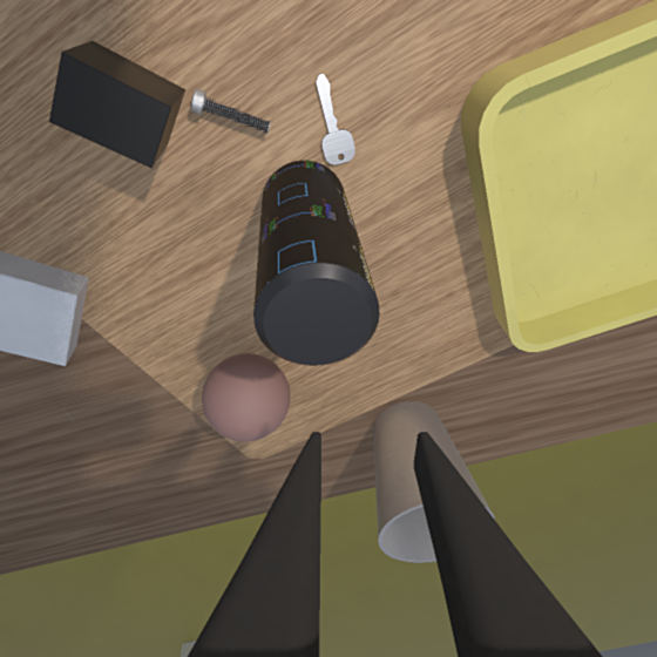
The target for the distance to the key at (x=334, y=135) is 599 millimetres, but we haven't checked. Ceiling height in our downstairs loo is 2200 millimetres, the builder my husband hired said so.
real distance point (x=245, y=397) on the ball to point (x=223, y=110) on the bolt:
180 millimetres.
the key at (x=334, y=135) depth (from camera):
270 millimetres.
